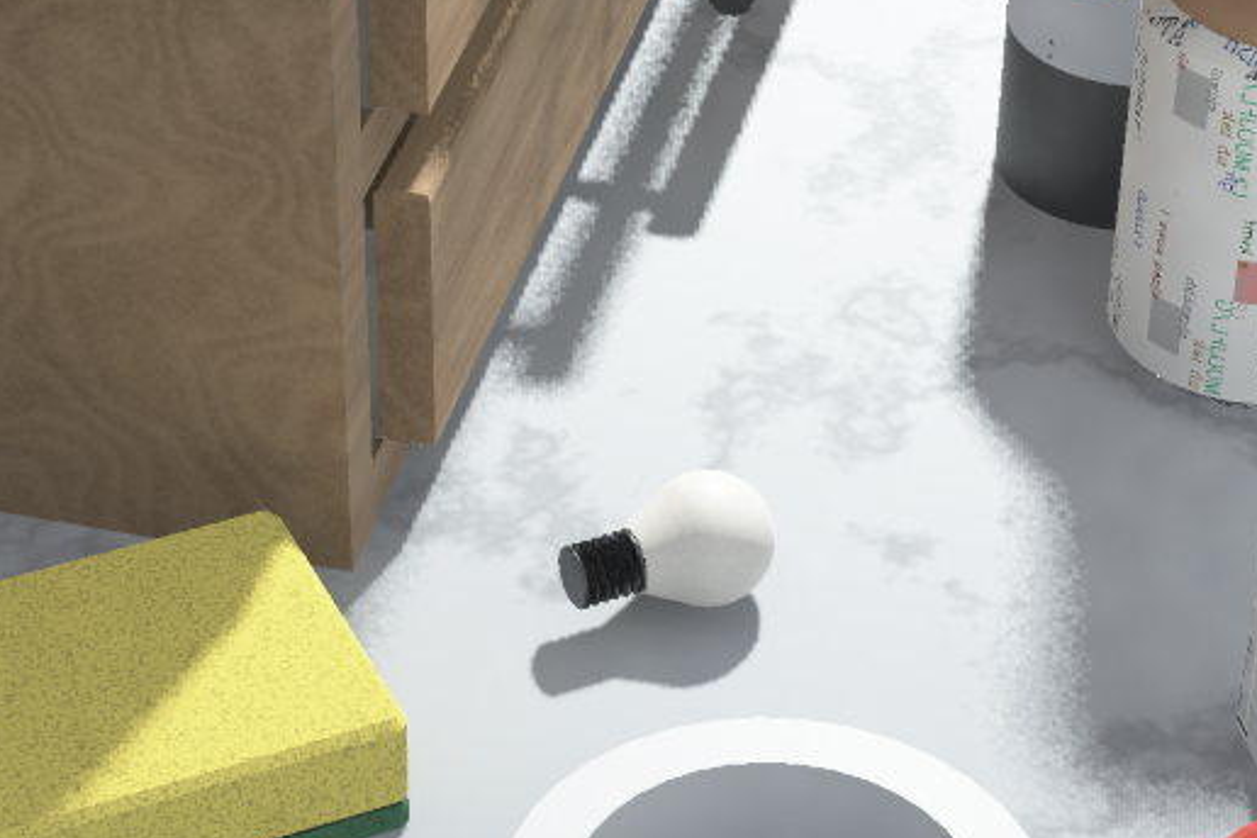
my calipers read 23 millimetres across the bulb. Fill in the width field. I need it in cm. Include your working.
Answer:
Physical size = 2.3 cm (as stated)
Answer: 2.3 cm
